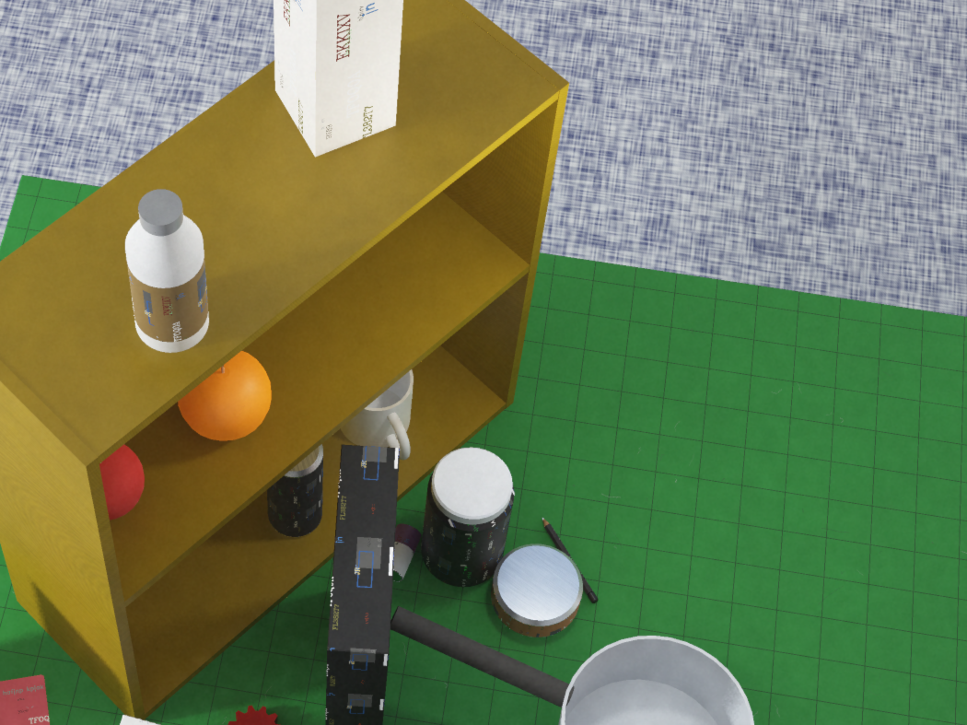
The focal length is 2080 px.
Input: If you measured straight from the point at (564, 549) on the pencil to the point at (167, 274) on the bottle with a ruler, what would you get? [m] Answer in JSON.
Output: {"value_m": 0.71}
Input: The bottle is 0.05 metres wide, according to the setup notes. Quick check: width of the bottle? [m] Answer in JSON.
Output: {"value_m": 0.05}
